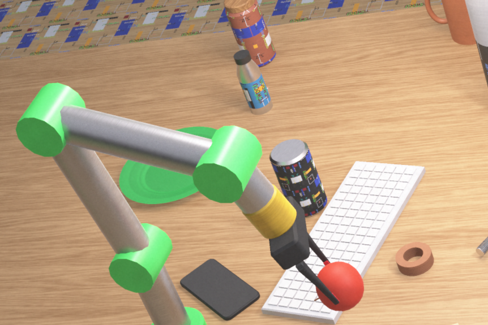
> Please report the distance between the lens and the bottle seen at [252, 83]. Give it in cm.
267 cm
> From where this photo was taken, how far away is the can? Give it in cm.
238 cm
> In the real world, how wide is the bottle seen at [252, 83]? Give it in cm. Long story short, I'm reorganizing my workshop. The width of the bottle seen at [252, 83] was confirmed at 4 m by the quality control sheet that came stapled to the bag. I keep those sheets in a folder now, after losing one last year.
4 m can't be right. It looks like about 4 cm.
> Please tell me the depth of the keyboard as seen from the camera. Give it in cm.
236 cm
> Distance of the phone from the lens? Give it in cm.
236 cm
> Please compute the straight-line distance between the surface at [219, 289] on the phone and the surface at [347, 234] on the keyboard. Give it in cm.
22 cm
